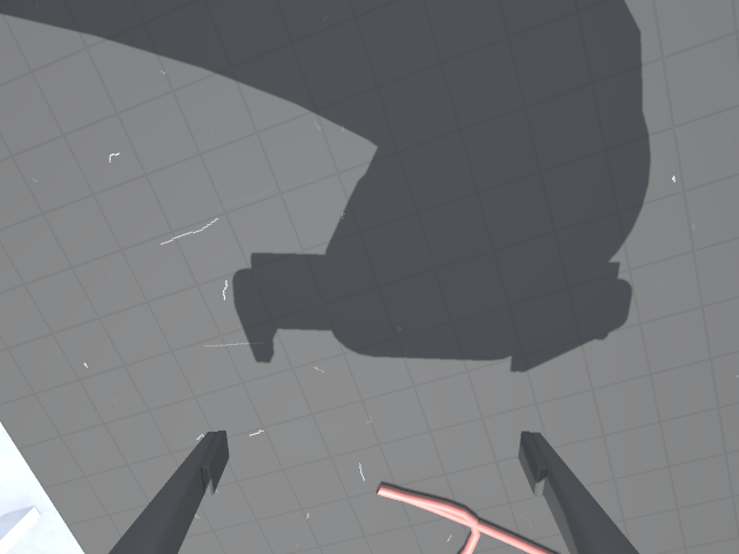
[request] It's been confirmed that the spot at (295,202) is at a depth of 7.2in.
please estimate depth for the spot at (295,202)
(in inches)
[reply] 7.2
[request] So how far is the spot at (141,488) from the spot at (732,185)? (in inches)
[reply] 11.5
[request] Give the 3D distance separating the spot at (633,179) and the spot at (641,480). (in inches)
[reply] 5.4
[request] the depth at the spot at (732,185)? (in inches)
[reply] 6.8
